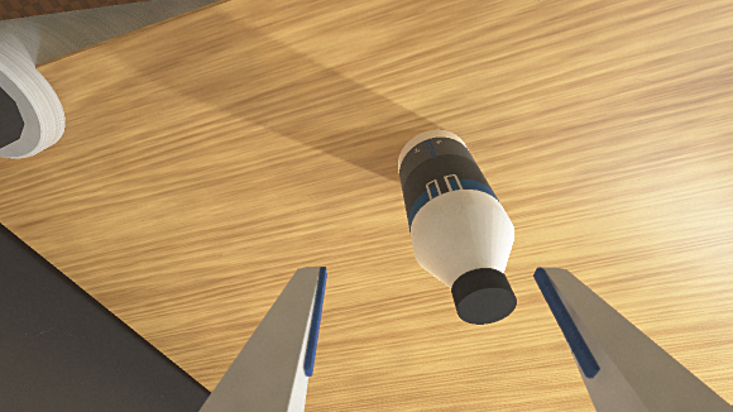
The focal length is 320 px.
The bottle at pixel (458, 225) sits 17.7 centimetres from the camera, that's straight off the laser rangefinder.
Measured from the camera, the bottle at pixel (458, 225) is 17.7 centimetres away.
